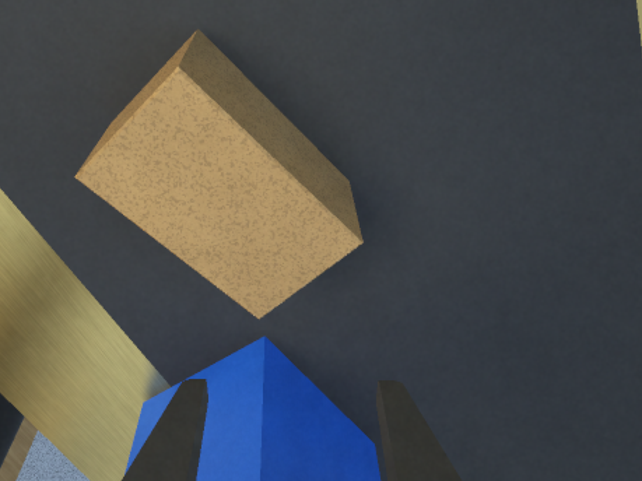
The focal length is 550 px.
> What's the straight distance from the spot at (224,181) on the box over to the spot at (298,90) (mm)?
47 millimeters
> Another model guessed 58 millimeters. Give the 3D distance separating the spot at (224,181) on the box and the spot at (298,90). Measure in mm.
47 millimeters
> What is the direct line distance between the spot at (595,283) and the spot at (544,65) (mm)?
95 millimeters
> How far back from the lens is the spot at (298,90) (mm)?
175 millimeters
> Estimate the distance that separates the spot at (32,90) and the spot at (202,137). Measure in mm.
71 millimeters
